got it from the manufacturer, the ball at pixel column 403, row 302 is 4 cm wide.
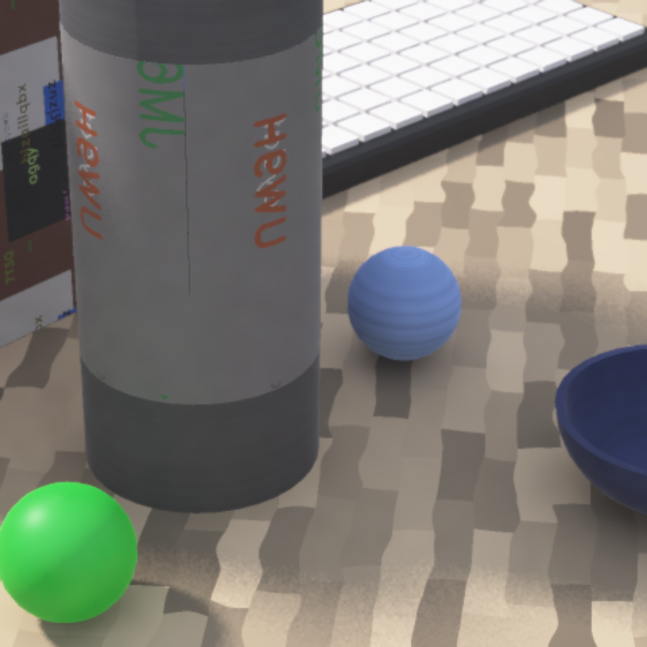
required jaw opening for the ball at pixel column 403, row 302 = 4 cm
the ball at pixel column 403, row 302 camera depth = 70 cm
